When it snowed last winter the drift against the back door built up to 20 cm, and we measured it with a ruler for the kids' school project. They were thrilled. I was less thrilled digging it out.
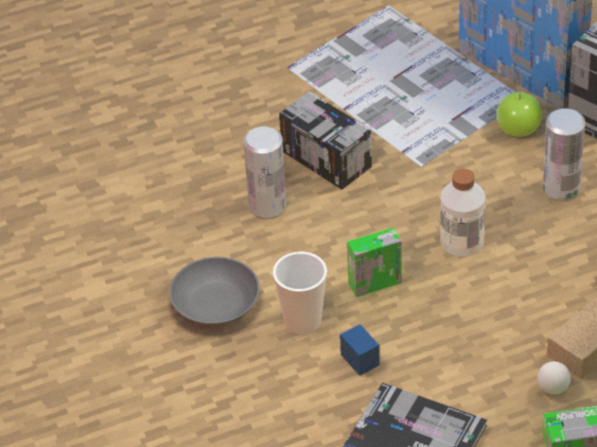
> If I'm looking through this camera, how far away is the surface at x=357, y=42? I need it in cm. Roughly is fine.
336 cm
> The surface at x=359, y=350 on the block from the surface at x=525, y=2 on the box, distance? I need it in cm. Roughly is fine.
61 cm
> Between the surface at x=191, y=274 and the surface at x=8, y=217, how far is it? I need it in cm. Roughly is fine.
30 cm
